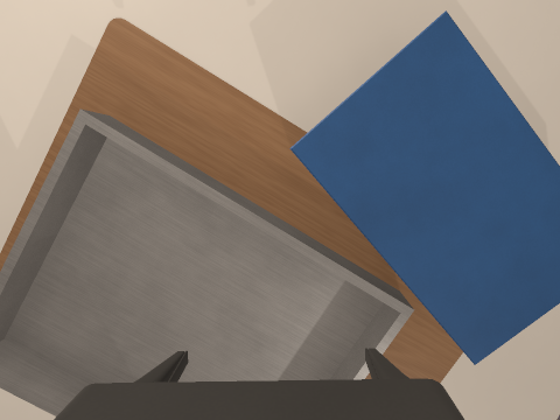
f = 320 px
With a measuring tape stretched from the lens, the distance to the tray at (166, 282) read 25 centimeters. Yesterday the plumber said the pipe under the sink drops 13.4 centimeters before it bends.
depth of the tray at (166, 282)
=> 25 centimeters
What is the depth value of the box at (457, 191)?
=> 18.1 centimeters
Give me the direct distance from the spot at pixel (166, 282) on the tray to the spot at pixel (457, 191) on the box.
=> 21.2 centimeters
